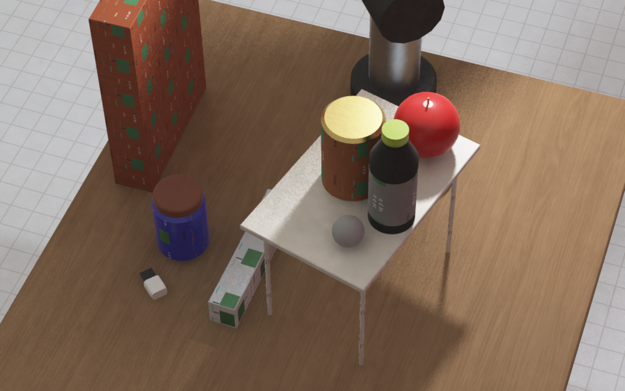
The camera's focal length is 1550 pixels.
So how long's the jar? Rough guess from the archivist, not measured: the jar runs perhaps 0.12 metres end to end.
Probably 0.11 metres.

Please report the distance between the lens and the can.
It's about 1.75 metres away.

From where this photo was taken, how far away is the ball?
Maybe 1.76 metres.

